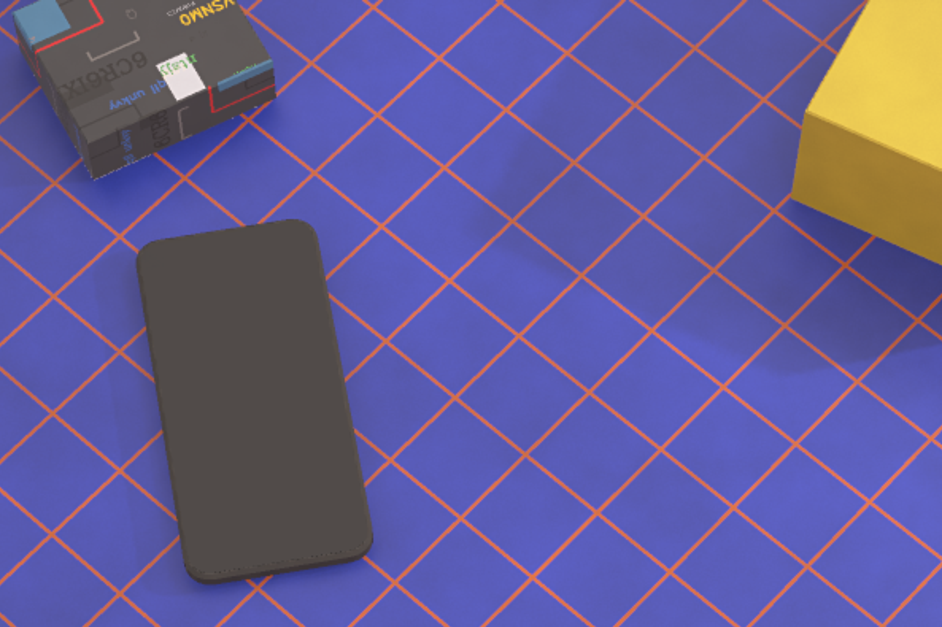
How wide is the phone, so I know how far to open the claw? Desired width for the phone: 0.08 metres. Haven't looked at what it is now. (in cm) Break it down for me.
Depth ≈ 134.9 cm
Edge pixels: (161, 416), (346, 385)
Apparent size = sqrt((346 - 161)^2 + (416 - 385)^2) = 188 px
Focal length ≈ 3460 px
Actual size = depth * apparent size / focal length = 134.9 * 188 / 3460 = 7.3 cm
